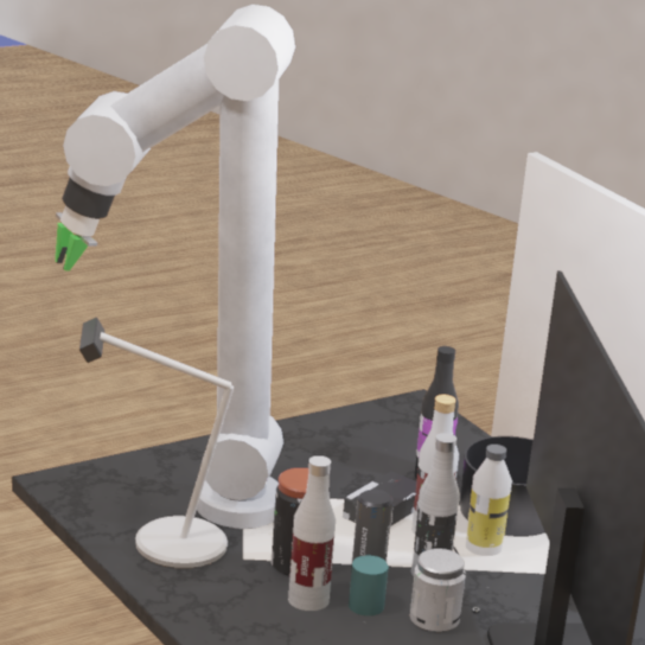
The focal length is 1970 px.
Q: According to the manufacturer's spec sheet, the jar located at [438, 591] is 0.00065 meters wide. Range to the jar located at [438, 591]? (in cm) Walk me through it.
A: 0.00065 meters can't be right, so I'll go by the picture.
Physical span ≈ 7.3 cm
Edge pixels: (412, 587), (463, 593)
Span in pixels = √((463 − 412)² + (593 − 587)²) = 51 px
Depth = focal length × physical span / span in pixels = 1970 × 7.3 / 51 = 282.0 cm
